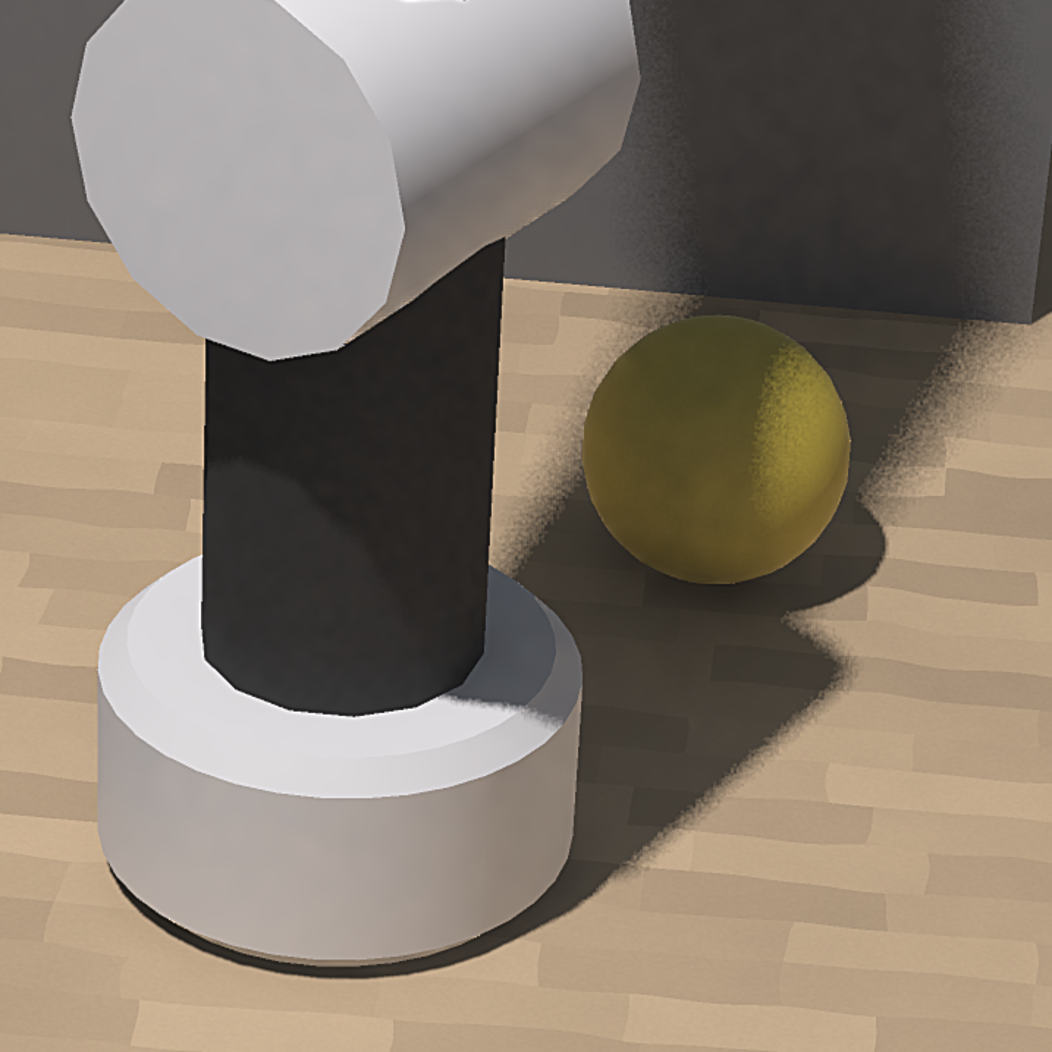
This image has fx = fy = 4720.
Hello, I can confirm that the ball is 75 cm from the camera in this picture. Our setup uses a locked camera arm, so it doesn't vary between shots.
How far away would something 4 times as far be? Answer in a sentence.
That comes to 300 cm.

